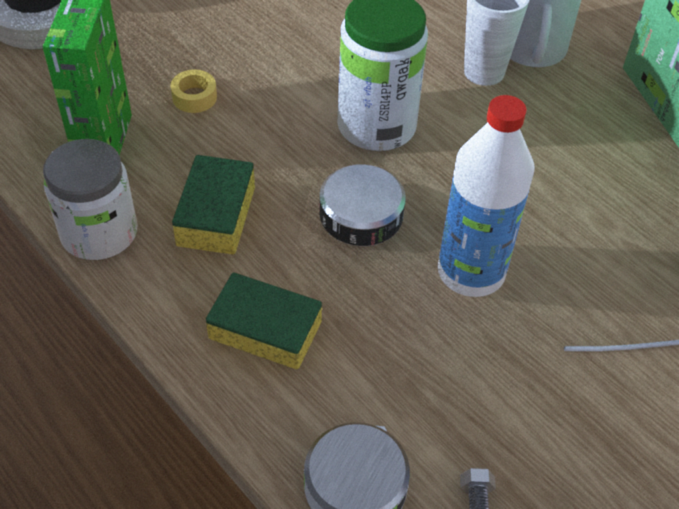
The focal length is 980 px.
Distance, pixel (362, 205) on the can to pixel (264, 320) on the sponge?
16 cm
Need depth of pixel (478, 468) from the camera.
79 cm
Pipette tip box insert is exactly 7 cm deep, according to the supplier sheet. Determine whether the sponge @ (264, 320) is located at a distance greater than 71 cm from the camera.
yes
